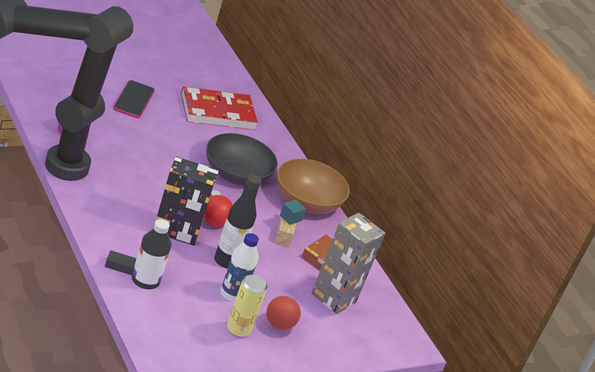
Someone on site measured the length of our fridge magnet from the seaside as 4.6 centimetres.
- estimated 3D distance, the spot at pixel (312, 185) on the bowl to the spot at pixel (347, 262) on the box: 45 centimetres
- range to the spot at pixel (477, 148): 312 centimetres
